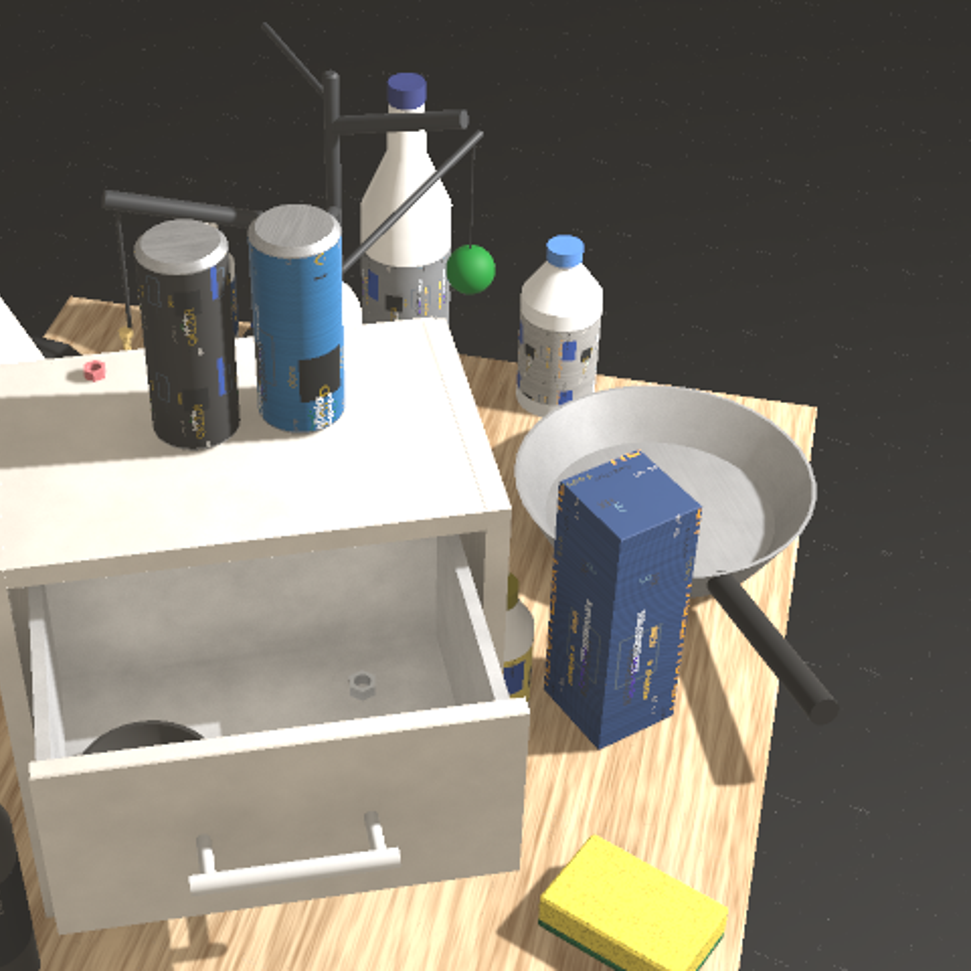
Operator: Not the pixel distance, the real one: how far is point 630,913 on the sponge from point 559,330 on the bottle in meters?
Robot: around 0.551 metres
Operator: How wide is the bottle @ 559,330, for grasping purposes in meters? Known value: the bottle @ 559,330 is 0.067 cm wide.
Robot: It looks closer to 0.067 metres, so I'd double-check that 0.067 cm.
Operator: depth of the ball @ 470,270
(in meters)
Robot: around 1.492 metres
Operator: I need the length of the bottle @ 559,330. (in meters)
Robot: around 0.153 metres
